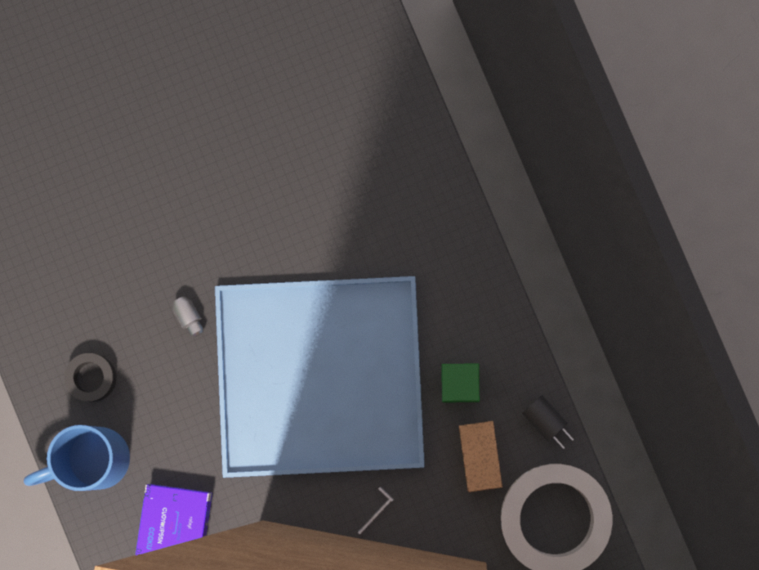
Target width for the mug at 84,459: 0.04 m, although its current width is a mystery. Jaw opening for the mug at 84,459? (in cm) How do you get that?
Distance ~ 166.9 cm
Edge pixels: (47, 455), (129, 462)
Span in the image = sqrt((129 - 47)**2 + (462 - 455)**2) = 82 px
Focal length ~ 1630 px
Actual span = distance * span in the image / focal length = 166.9 * 82 / 1630 = 8.4 cm
